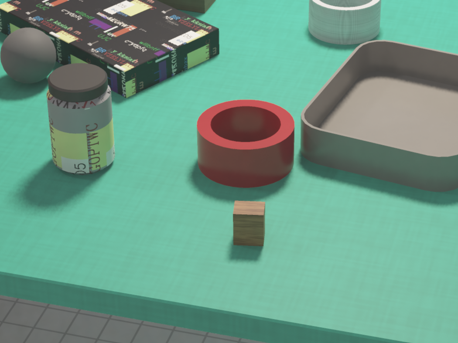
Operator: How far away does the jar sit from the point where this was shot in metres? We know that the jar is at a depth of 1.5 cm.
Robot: Roughly 1.49 m. The 1.5 cm figure must have the wrong number or unit.
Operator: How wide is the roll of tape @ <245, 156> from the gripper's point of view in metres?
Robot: 0.1 m.
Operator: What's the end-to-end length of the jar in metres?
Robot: 0.12 m.
